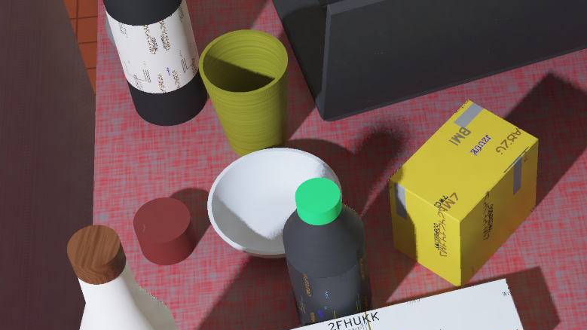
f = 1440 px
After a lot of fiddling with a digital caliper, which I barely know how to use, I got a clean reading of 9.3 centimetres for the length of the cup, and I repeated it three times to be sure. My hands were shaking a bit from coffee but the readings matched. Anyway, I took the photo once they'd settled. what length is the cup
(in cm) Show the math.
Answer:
True span = 9.3 cm (as stated)
Answer: 9.3 cm
